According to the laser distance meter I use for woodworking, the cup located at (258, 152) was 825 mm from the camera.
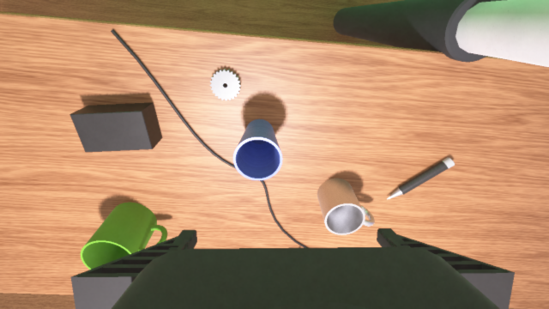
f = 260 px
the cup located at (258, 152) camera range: 825 mm
